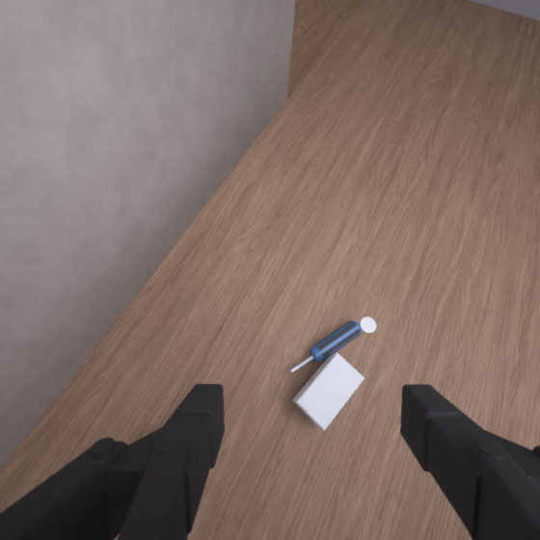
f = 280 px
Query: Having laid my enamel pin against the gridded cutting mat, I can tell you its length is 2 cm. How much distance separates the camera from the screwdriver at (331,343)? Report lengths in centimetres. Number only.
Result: 34
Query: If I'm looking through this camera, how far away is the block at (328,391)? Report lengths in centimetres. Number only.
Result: 30
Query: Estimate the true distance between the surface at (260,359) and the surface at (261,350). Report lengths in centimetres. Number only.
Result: 1
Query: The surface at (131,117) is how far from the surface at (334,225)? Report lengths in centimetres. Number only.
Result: 45
